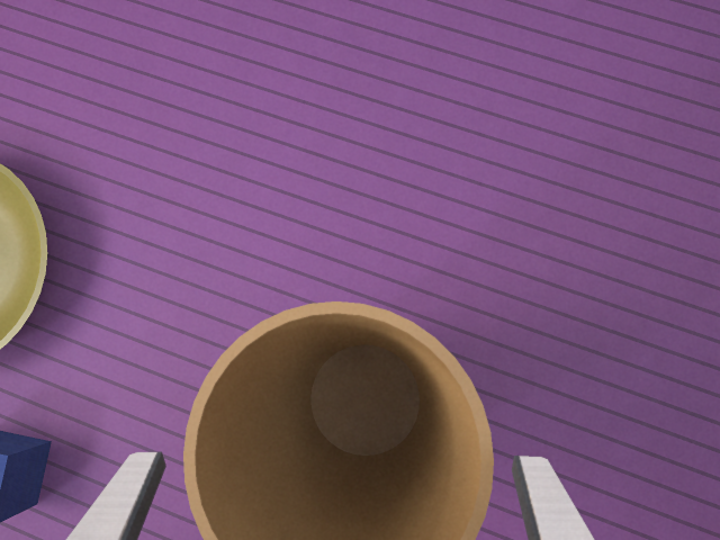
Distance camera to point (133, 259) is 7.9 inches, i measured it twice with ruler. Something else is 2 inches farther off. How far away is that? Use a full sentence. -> It works out to 9.9 inches.
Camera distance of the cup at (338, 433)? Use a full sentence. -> The distance from the camera to the cup at (338, 433) is 7.3 inches.
